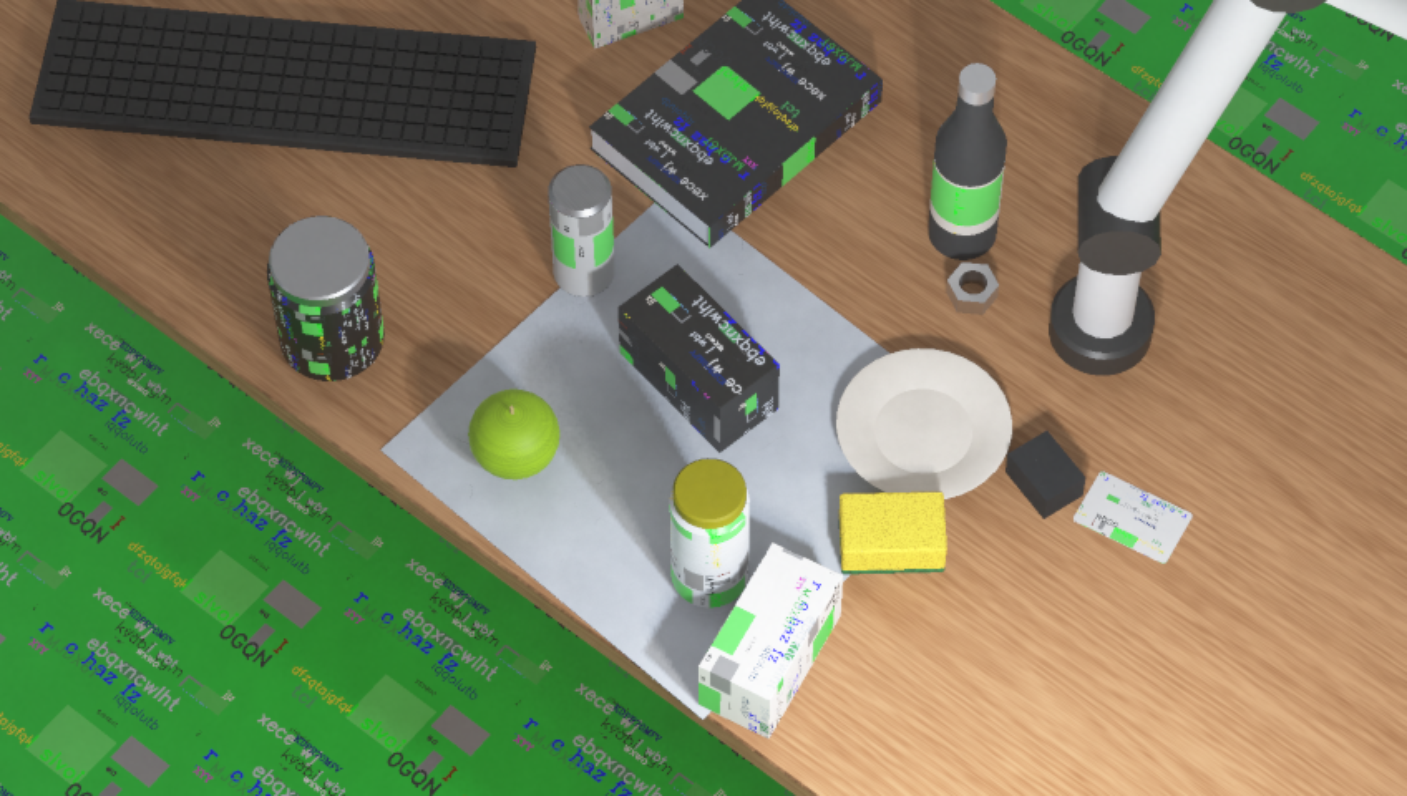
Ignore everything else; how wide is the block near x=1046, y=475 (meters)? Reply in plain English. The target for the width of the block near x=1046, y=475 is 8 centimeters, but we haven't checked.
My estimate is 0.06 m.

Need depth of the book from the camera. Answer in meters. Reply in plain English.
That's 3.4 m.

